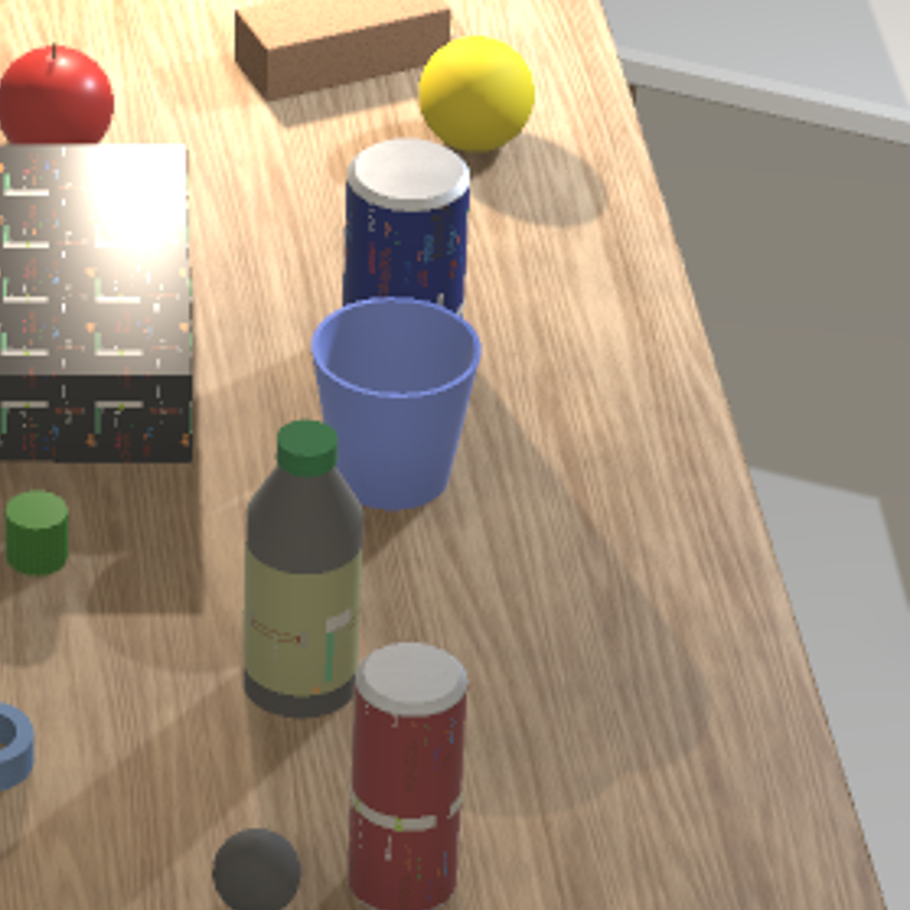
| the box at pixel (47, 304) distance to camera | 3.04 metres |
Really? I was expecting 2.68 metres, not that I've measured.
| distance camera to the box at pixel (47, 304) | 3.04 metres |
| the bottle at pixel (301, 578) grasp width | 0.06 metres |
